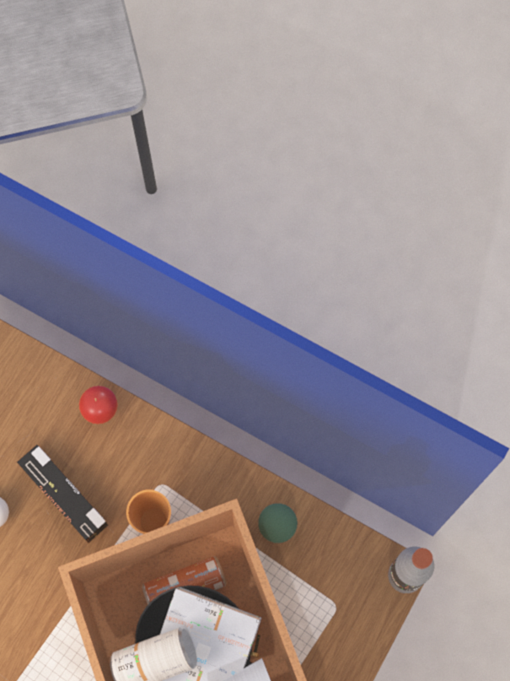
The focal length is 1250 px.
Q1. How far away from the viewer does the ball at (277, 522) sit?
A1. around 2.1 metres

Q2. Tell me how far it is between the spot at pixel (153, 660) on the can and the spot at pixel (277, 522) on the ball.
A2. around 0.32 metres

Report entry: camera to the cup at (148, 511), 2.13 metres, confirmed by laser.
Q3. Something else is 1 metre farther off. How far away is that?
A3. 3.13 metres

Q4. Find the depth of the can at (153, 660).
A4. around 1.89 metres

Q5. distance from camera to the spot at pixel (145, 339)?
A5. around 2.58 metres

